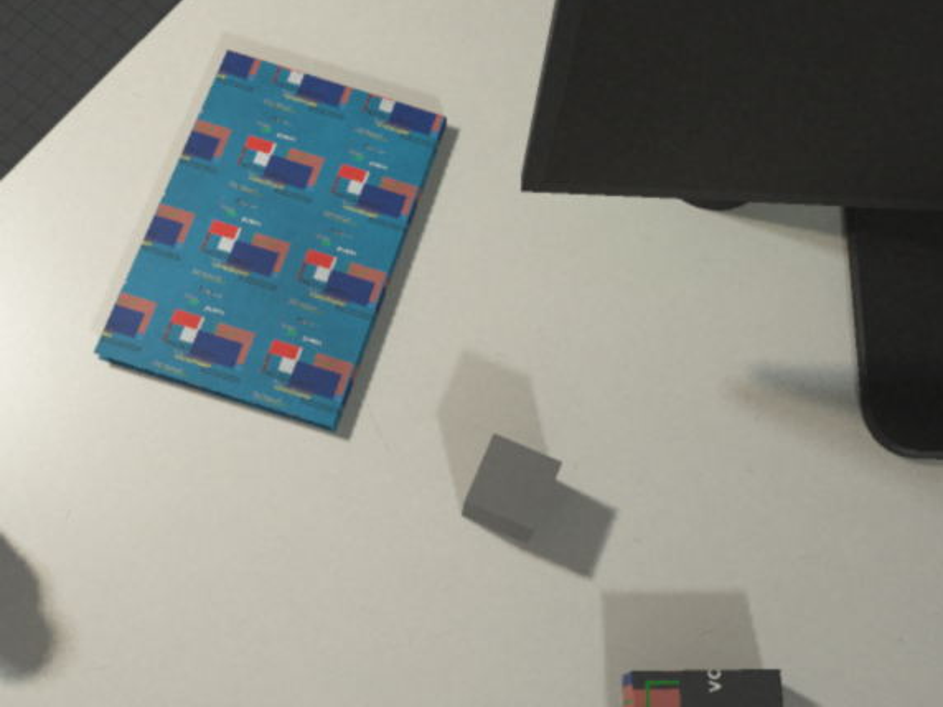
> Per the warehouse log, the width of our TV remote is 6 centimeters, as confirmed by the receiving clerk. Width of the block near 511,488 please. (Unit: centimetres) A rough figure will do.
Approximately 3 centimeters.
